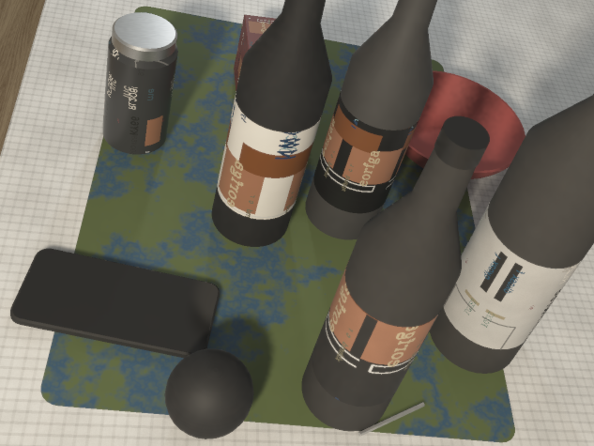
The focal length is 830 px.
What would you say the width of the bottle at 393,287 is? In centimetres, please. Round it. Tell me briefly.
7 centimeters or so.
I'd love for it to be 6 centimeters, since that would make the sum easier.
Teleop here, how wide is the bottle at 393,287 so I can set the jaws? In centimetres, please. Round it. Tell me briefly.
7 centimeters or so.
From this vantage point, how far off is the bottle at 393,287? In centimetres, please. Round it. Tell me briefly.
It's 55 centimeters away.
